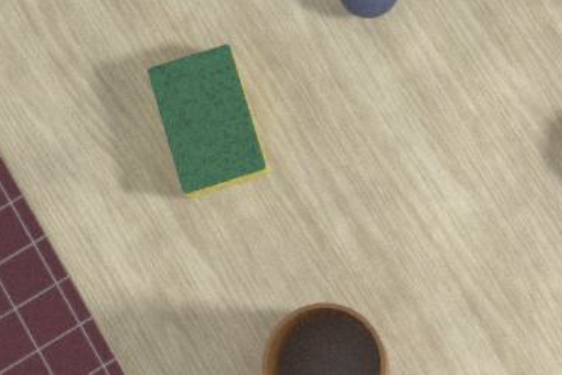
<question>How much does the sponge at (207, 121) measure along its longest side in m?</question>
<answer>0.09 metres.</answer>
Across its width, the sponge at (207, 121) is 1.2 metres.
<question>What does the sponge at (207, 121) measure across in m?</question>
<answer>I think there's been a mix-up: it looks like 0.06 metres, not 1.2 metres.</answer>
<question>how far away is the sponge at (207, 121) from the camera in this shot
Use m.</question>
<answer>1.27 metres.</answer>
